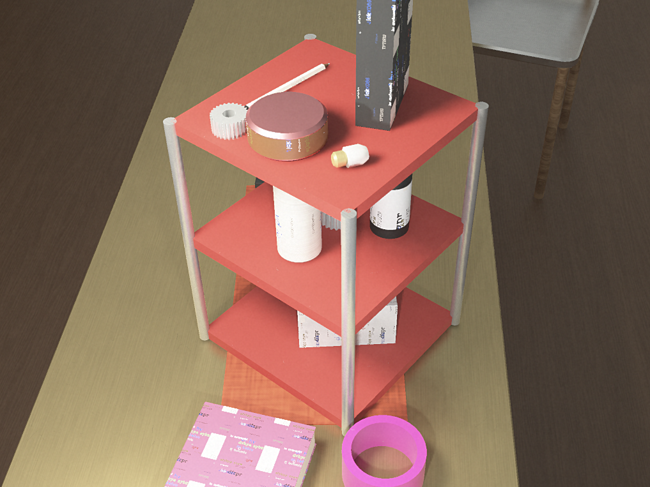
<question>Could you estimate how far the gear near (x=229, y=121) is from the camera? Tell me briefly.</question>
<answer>901 mm, roughly.</answer>
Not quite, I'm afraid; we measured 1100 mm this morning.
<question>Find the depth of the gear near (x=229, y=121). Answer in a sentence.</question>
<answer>The camera is 1100 mm from the gear near (x=229, y=121).</answer>
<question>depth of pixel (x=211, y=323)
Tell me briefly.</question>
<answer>1432 mm.</answer>
